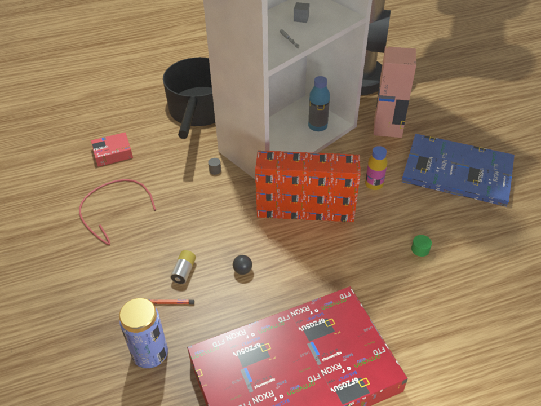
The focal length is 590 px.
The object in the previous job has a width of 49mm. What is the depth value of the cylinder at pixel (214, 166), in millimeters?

Maybe 1373mm.

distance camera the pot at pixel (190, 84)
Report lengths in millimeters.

The camera is 1606mm from the pot at pixel (190, 84).

